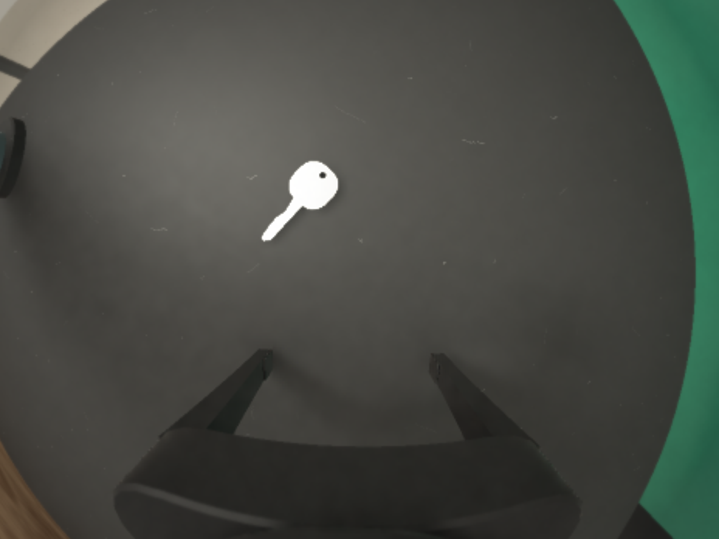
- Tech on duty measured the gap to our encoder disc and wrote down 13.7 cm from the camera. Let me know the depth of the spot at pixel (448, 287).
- The distance between the lens and the spot at pixel (448, 287) is 15.9 cm.
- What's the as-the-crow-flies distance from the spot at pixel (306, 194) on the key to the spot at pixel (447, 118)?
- A straight line from the spot at pixel (306, 194) on the key to the spot at pixel (447, 118) would be 9.1 cm long.
